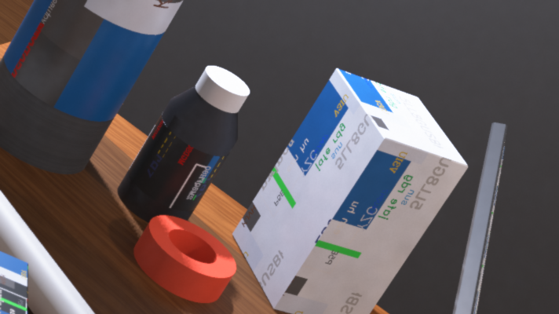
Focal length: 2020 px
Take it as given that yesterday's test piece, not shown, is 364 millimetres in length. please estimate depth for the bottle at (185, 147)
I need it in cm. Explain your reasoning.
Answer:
Physical size: about 10.3 cm
Edge pixels: (143, 220), (231, 73)
Size in the image = sqrt((231 - 143)^2 + (220 - 73)^2) = 171 px
Depth = focal length * physical size / size in the image = 2020 * 10.3 / 171 = 121.7 cm
